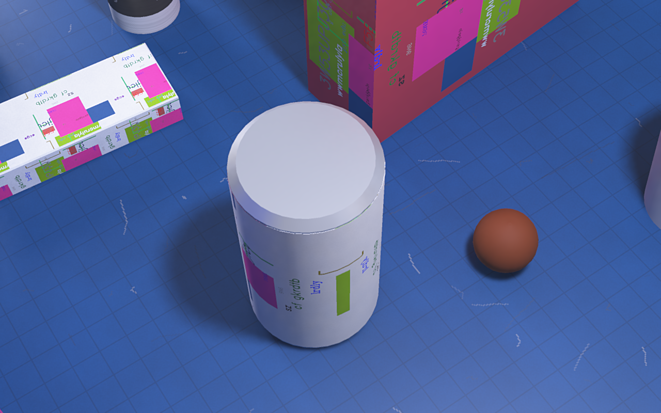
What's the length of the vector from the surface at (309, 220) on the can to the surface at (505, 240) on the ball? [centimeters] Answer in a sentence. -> The distance is about 13.7 cm.
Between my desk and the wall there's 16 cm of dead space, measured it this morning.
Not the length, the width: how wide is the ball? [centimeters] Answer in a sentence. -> It measures about 3.2 cm.
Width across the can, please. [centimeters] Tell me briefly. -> Approximately 6.4 cm.
